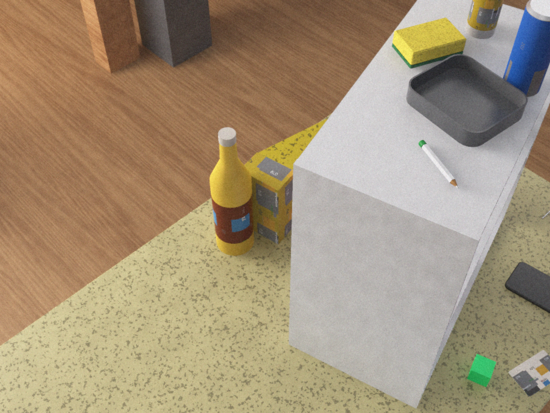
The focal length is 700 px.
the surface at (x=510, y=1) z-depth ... 3063 mm
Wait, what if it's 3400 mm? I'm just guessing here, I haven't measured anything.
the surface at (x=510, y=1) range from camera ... 3063 mm
